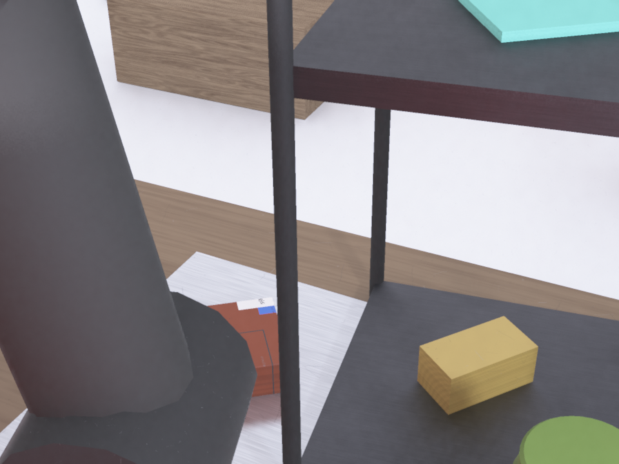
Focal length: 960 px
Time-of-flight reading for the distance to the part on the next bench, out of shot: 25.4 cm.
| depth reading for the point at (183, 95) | 275.4 cm |
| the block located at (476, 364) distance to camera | 69.4 cm |
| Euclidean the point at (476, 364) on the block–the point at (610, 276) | 138.9 cm |
